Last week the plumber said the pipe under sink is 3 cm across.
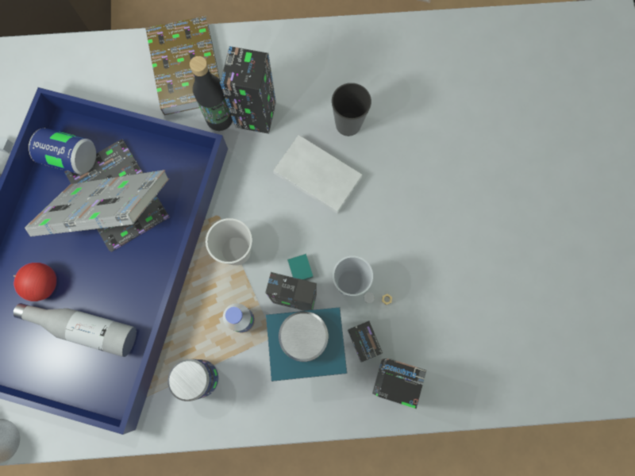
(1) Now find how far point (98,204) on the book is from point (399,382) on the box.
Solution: 64.3 cm
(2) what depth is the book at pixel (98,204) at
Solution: 106.3 cm
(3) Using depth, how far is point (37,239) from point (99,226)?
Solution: 24.4 cm
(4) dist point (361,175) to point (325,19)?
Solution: 38.9 cm
